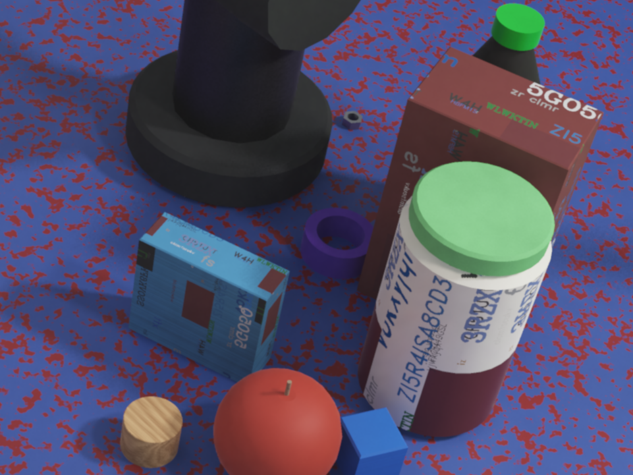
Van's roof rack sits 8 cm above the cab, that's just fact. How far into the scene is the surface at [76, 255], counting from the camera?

95.6 cm

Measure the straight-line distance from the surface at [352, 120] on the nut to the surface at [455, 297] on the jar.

31.5 cm

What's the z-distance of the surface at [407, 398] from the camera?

87.4 cm

